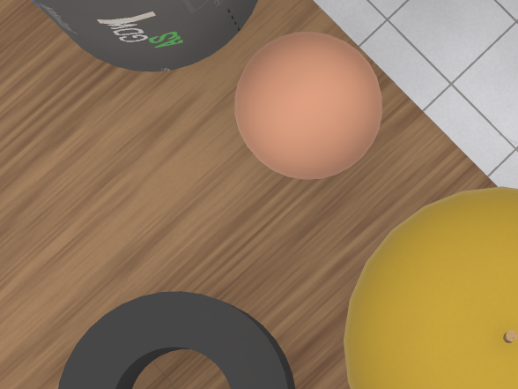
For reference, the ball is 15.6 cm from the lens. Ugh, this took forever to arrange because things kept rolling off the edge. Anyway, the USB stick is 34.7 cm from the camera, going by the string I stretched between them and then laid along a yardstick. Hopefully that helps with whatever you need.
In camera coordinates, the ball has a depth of 15.6 cm.
